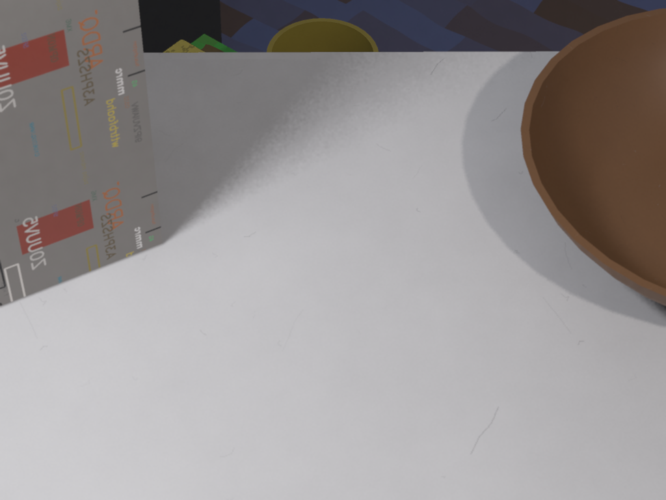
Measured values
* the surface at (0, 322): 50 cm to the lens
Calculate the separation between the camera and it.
Based on your figure, 50 cm.
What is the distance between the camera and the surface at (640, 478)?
The camera is 46.3 cm from the surface at (640, 478).
